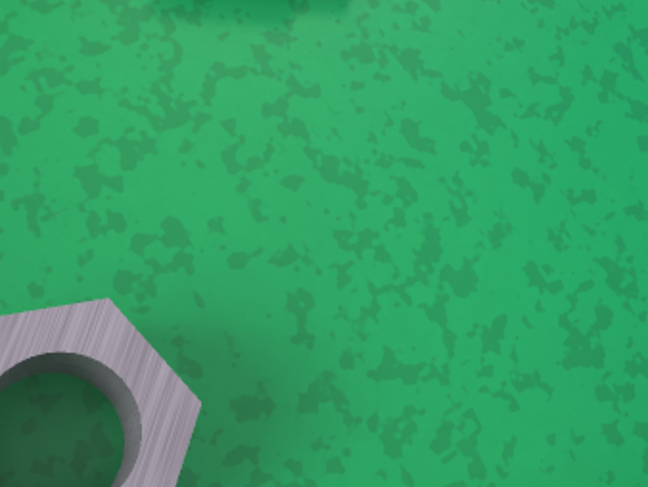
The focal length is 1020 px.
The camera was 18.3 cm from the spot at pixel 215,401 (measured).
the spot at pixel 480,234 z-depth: 21 cm
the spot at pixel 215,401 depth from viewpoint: 18.3 cm
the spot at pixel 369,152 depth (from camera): 20.7 cm
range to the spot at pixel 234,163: 19.7 cm
